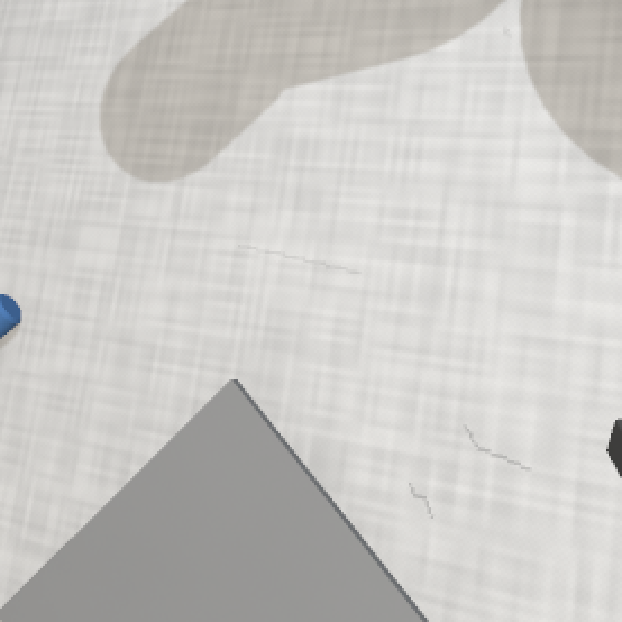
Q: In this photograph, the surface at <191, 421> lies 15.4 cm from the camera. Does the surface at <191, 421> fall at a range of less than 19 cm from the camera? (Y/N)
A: Y
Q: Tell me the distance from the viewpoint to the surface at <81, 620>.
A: That's 15.6 cm.
